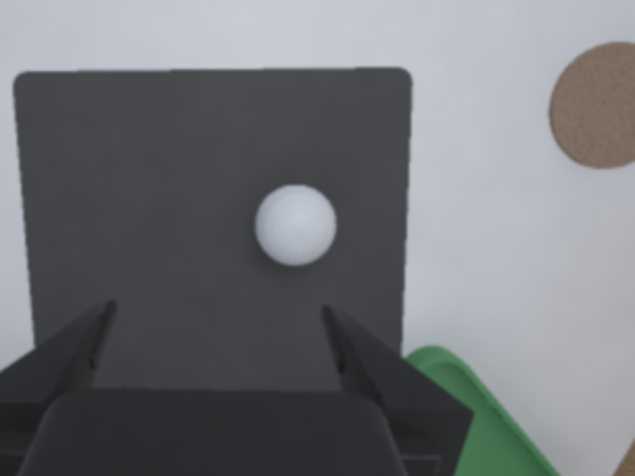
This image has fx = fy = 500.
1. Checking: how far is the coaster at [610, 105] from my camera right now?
~16.4 in
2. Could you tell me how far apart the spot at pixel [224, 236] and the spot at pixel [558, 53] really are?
~11.1 in
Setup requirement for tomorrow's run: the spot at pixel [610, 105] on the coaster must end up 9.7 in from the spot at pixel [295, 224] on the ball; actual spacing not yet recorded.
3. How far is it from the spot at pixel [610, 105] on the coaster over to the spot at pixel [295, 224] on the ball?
~10.3 in
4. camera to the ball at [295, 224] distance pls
~12.9 in
